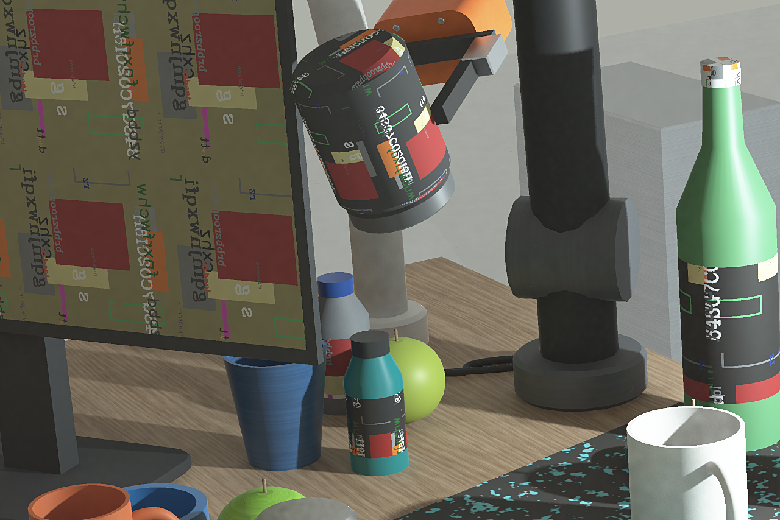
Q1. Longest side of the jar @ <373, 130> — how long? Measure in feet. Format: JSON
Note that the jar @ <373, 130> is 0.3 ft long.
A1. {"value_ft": 0.3}

